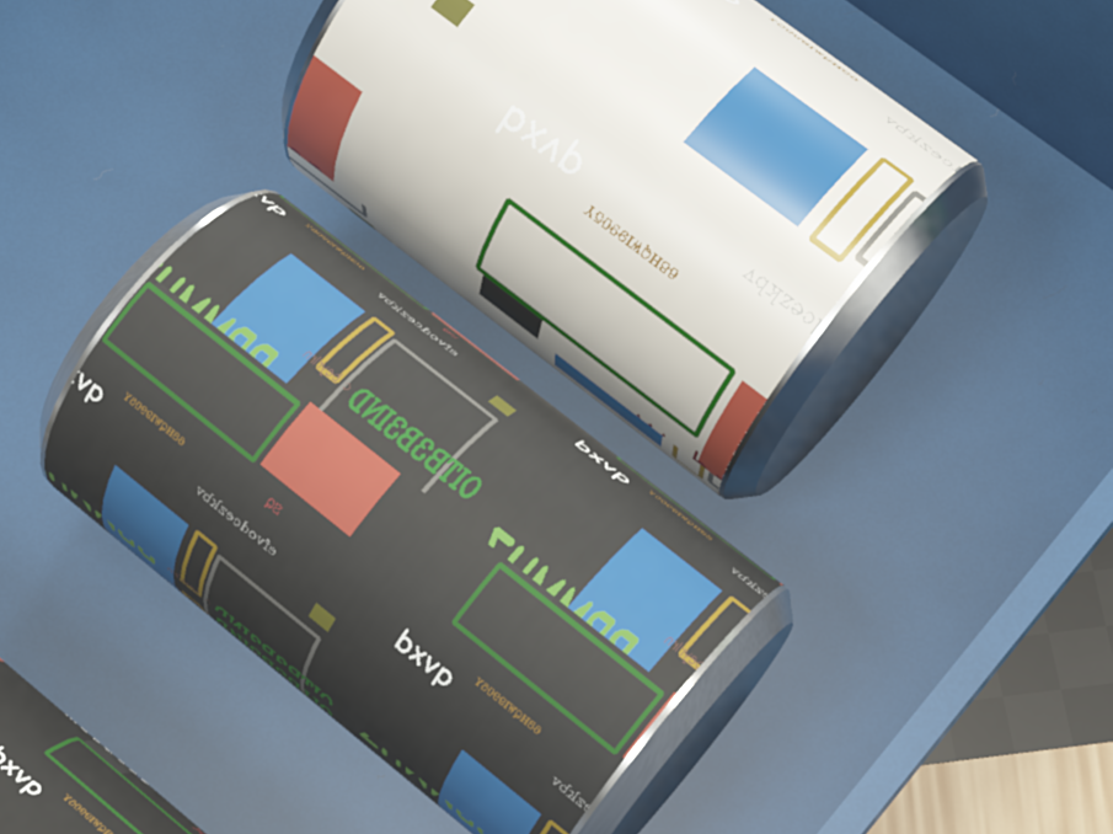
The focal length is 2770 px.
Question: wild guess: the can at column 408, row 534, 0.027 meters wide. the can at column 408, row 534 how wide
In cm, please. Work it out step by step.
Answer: Depth ≈ 47.0 cm
Opposite edges: (283, 677), (519, 382)
Size in pixels = √((519 − 283)² + (677 − 382)²) = 378 px
Actual size = depth × size in pixels / focal length = 47.0 × 378 / 2770 = 6.4 cm
